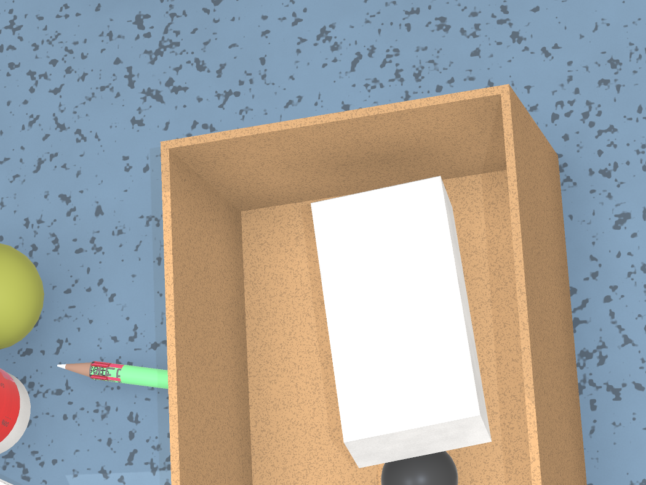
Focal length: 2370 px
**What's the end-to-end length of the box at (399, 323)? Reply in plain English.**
Probably 0.15 m.

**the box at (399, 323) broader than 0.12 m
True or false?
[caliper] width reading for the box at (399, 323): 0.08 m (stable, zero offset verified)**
False.

